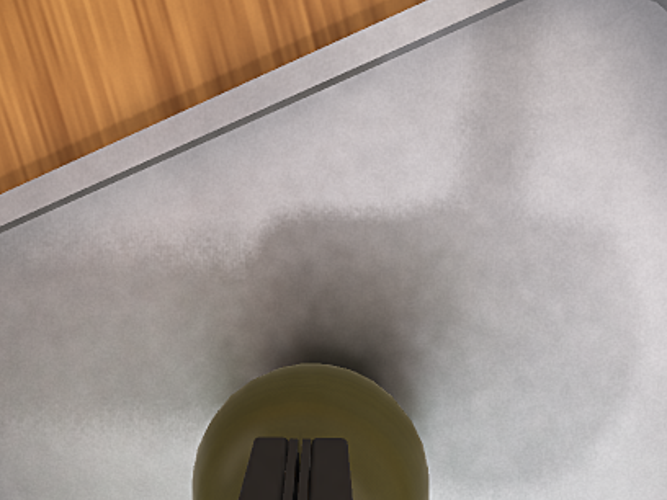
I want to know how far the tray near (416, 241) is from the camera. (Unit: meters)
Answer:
The z-distance from the camera to the tray near (416, 241) is 0.196m.
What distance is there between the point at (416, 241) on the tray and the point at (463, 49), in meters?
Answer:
The direct distance between the point at (416, 241) on the tray and the point at (463, 49) works out to 0.049m.
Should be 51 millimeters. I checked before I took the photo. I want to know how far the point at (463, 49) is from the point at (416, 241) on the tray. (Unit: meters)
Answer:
Measured point to point, the point at (416, 241) on the tray and the point at (463, 49) are 0.051m apart.
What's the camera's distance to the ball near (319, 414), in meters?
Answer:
The depth of the ball near (319, 414) is 0.167m.
